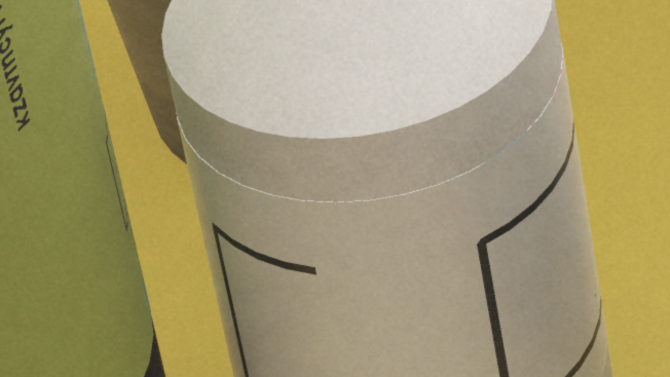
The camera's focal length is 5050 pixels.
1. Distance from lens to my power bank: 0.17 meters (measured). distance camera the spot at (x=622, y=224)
~0.876 meters.
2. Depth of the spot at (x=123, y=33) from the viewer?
~0.893 meters.
